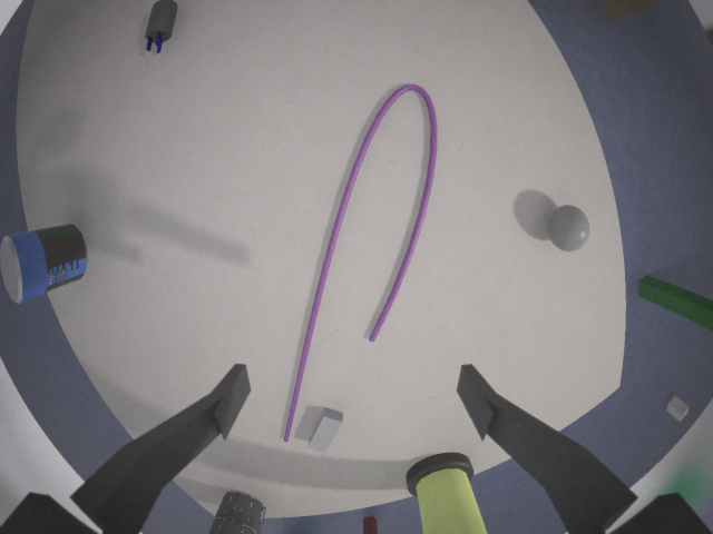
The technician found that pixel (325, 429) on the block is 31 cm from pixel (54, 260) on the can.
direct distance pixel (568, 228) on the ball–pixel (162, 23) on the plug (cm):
37.5
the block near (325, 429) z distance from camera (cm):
22.4
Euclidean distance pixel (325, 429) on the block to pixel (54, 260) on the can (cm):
31
